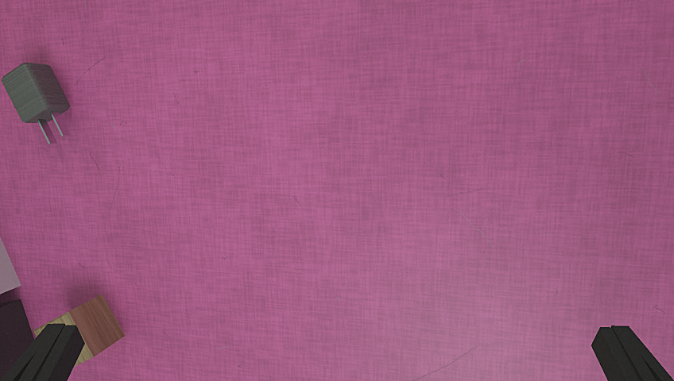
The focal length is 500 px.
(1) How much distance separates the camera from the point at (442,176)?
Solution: approximately 30.5 cm
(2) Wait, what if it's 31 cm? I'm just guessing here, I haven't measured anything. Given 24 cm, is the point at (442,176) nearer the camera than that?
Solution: no
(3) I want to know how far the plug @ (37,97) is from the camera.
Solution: approximately 33.8 cm
